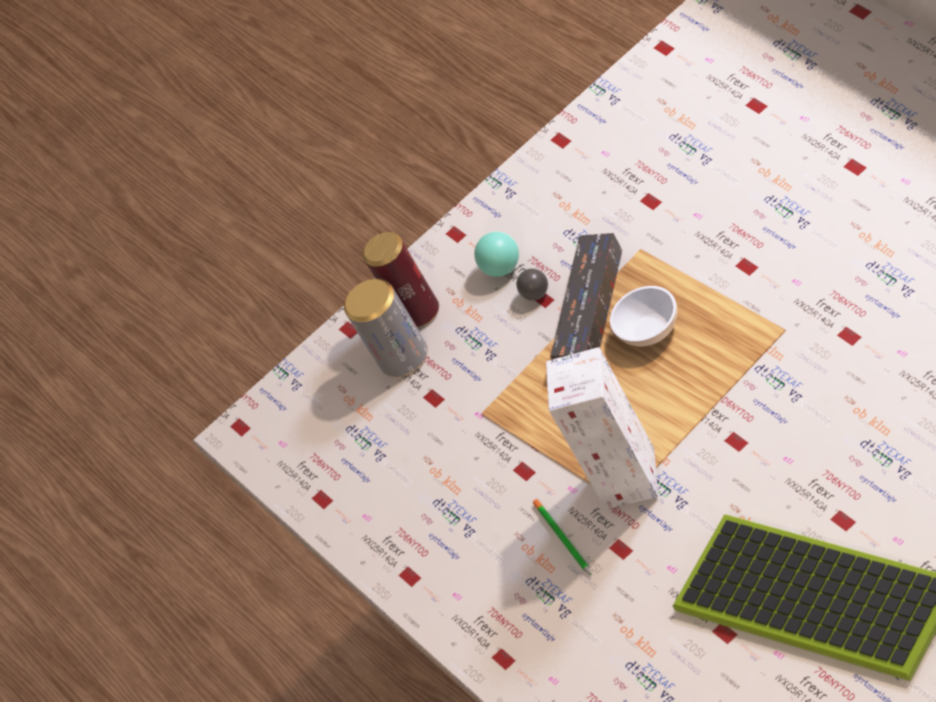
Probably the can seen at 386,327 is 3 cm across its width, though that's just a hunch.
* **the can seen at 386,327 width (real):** 6 cm
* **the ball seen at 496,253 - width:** 5 cm
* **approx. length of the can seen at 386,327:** 13 cm
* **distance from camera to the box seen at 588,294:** 379 cm
